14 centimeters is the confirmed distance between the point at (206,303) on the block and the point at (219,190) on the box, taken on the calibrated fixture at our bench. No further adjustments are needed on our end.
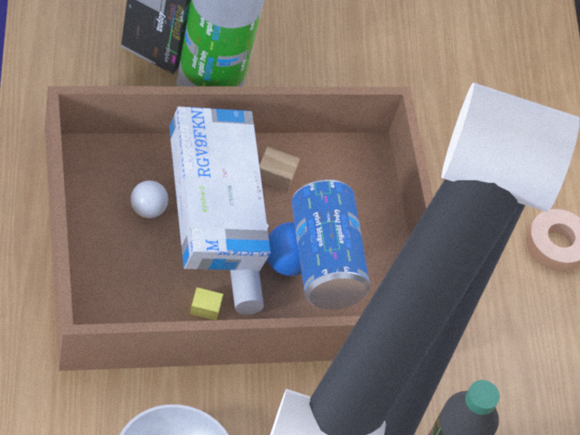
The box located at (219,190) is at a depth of 198 centimeters.
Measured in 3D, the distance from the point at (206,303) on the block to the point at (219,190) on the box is 14 centimeters.
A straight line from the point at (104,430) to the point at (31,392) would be 10 centimeters long.
